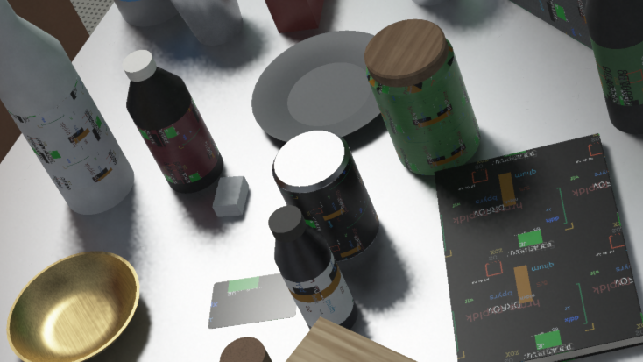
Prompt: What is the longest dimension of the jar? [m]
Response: Looks like 0.15m.

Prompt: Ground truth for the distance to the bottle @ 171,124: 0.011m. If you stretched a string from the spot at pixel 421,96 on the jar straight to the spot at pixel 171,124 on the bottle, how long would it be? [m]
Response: Roughly 0.26m in a straight line.

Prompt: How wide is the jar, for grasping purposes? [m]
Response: The jar: about 0.08m.

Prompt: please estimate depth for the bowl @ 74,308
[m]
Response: Approximately 1.47m.

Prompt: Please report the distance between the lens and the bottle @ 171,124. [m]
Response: About 1.48m, going by the photo. Is 0.011m a typo?

